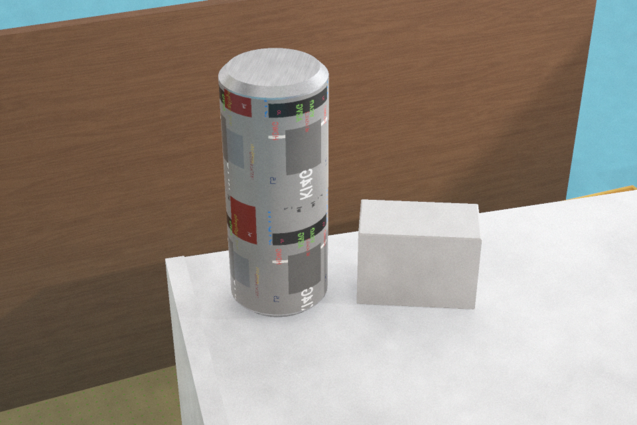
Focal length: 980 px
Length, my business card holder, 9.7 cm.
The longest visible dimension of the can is 14 cm.
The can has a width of 5 cm.
